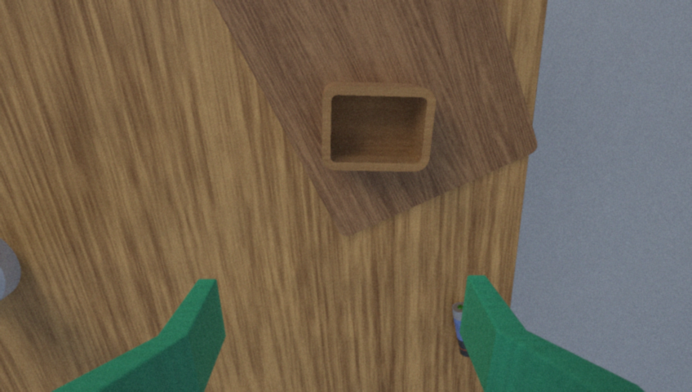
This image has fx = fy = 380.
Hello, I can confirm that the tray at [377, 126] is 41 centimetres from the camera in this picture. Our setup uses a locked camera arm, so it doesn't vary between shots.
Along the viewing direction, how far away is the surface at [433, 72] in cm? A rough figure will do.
Roughly 40 centimetres

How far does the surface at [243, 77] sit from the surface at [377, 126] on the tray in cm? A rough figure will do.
Roughly 15 centimetres

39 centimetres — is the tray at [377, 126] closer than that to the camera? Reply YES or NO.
NO

